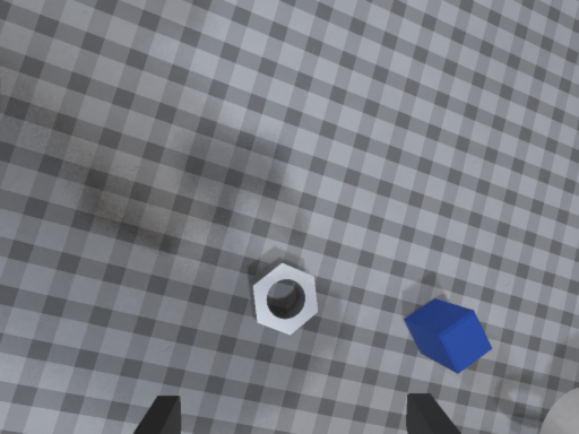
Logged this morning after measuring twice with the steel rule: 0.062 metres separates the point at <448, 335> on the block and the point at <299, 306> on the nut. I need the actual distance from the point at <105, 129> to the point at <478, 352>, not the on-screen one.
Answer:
0.179 metres.
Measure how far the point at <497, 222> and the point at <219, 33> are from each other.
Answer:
0.163 metres.
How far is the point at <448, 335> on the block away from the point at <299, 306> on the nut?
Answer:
0.062 metres.
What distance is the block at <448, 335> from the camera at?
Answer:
0.163 metres.
